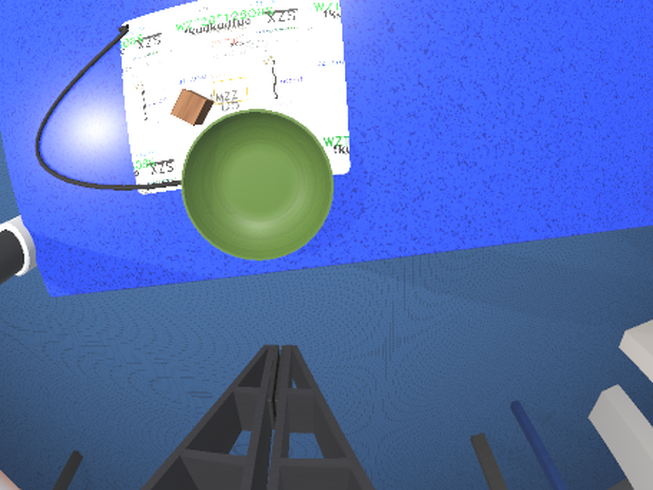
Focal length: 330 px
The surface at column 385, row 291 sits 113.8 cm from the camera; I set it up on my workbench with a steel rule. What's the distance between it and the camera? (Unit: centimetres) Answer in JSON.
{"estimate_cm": 113.8}
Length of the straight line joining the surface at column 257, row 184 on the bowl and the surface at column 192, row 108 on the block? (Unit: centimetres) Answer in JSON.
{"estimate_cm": 11}
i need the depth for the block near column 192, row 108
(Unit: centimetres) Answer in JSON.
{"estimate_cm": 29.7}
